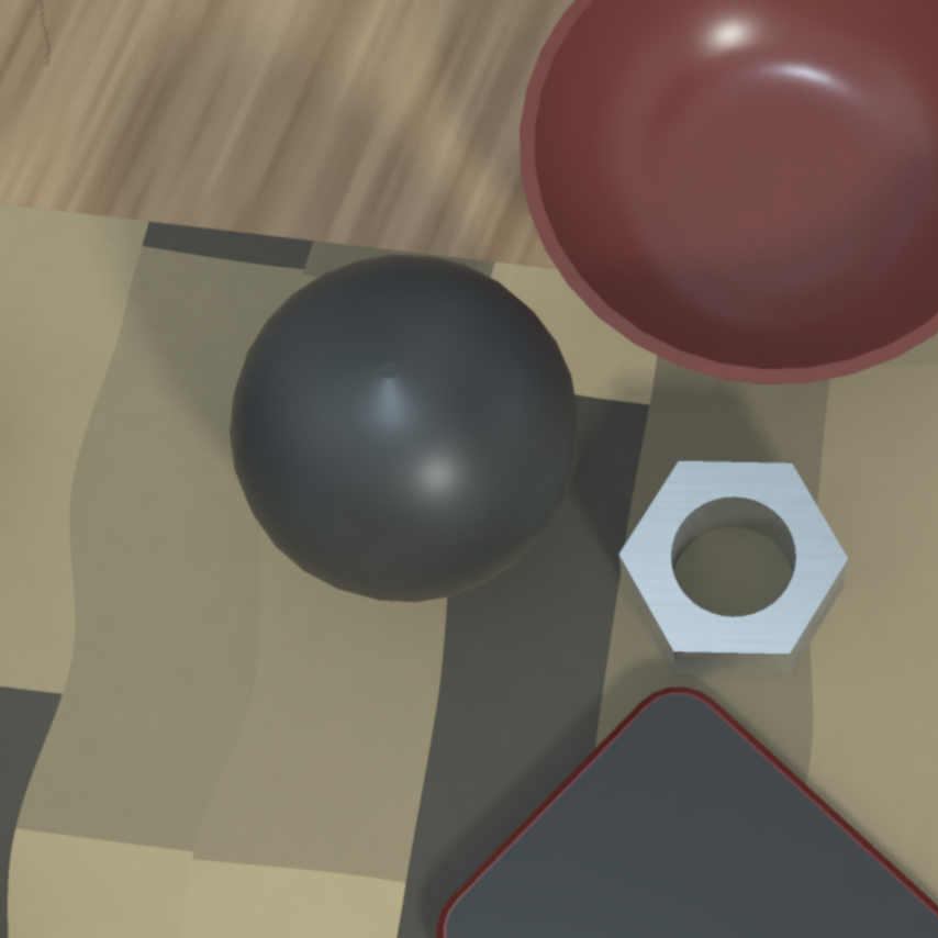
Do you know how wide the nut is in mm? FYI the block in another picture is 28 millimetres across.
43
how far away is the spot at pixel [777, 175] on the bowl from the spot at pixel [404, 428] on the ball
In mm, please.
120
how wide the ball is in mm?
65
